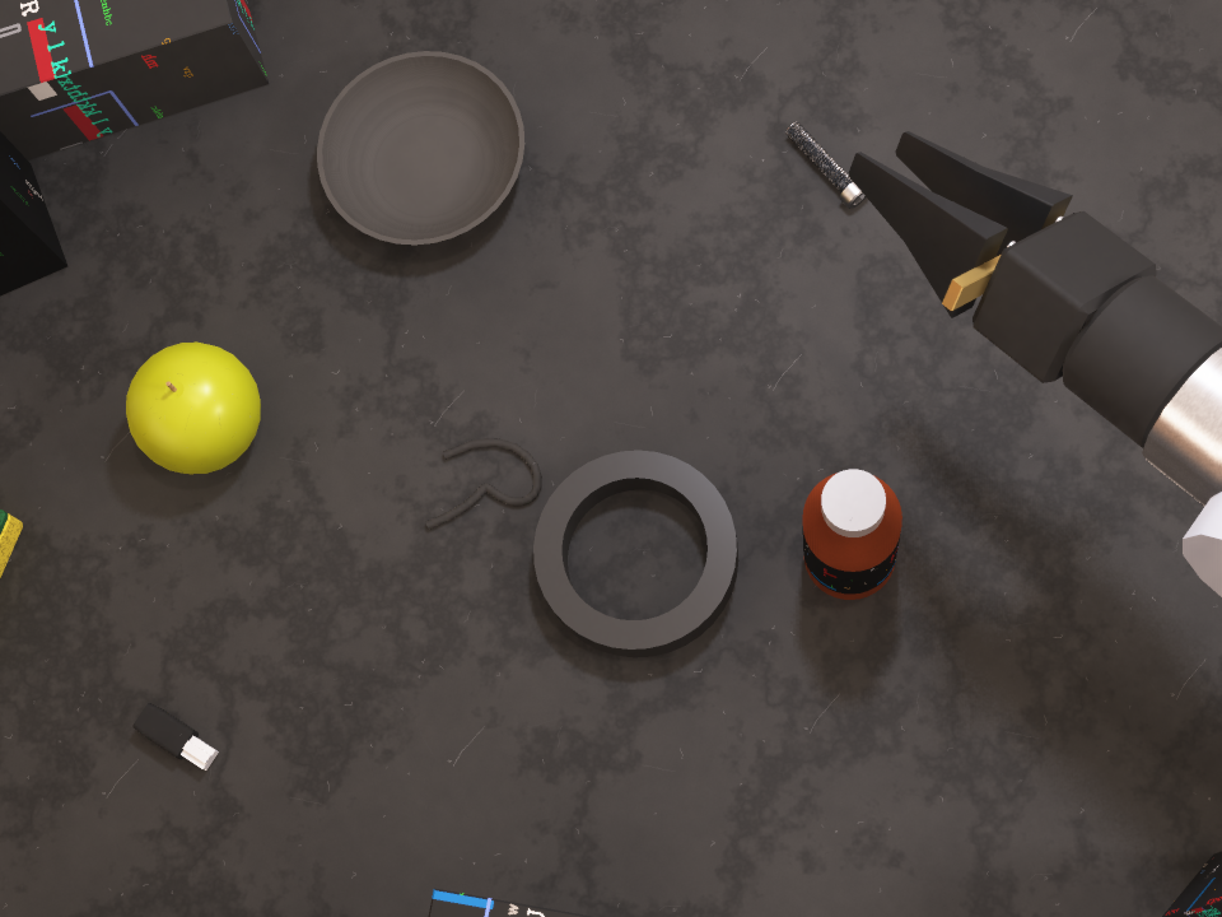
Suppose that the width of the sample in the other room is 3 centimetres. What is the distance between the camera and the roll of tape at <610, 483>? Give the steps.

Actual size ≈ 10.6 cm
Endpoints: (533, 554), (737, 554)
Size in pixels = 737 - 533 = 204 px
Focal length ≈ 1930 px
Depth = focal length * actual size / size in pixels = 1930 * 10.6 / 204 = 100.3 cm
